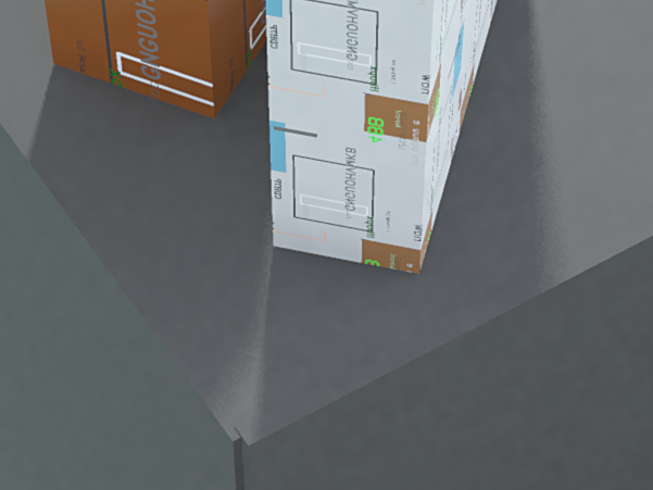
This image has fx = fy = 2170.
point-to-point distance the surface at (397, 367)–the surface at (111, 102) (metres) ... 0.17
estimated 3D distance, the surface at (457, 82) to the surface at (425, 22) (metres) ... 0.108
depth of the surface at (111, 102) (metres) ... 0.856
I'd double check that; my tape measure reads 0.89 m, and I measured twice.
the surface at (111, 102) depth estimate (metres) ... 0.89
